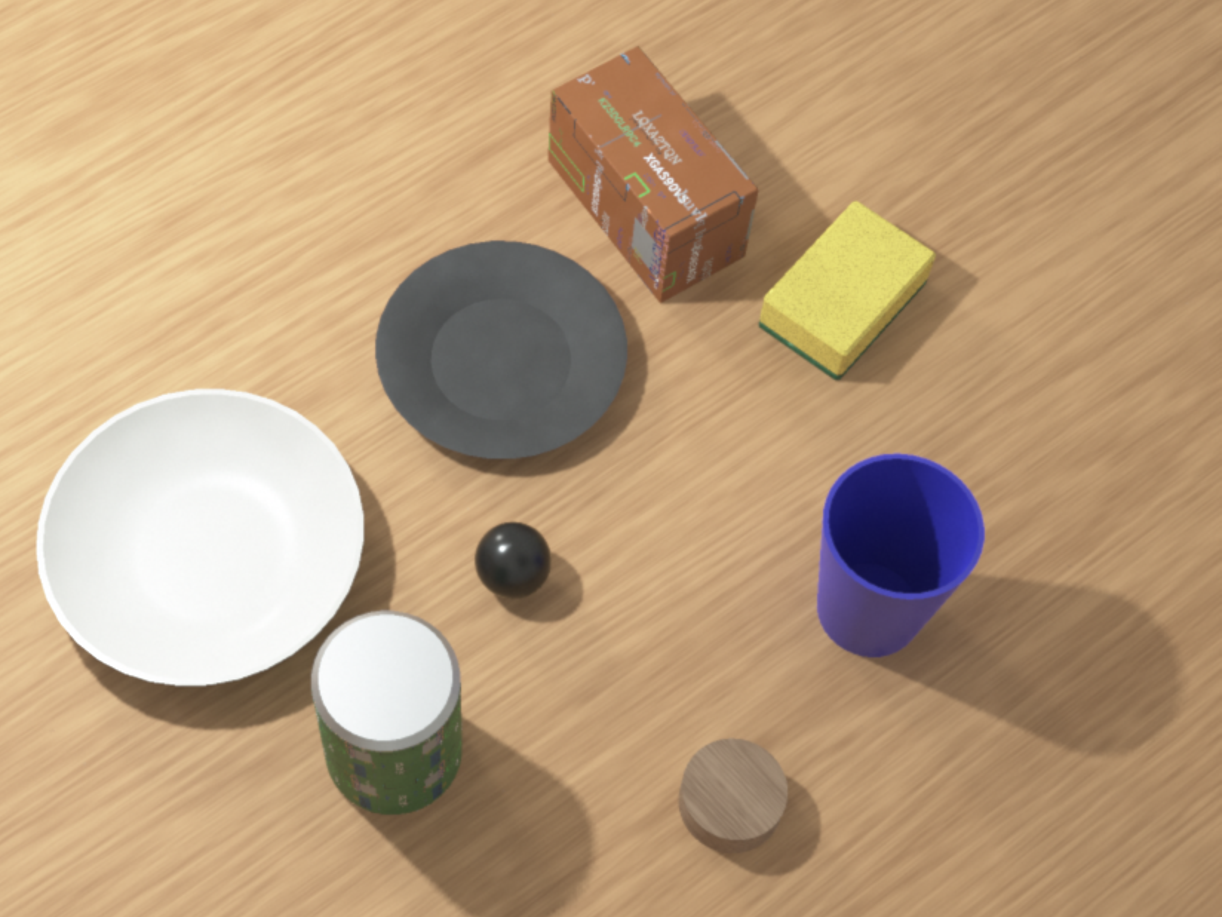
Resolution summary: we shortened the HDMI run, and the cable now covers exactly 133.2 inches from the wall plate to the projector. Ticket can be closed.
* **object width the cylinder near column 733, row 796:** 2.1 inches.
